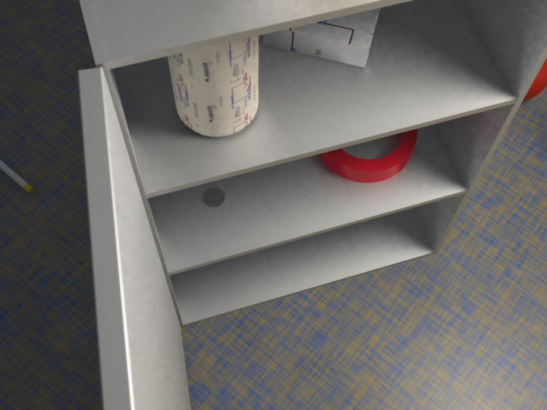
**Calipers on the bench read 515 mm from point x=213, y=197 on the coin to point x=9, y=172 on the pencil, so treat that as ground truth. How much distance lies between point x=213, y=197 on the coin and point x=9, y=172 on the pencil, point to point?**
515 mm

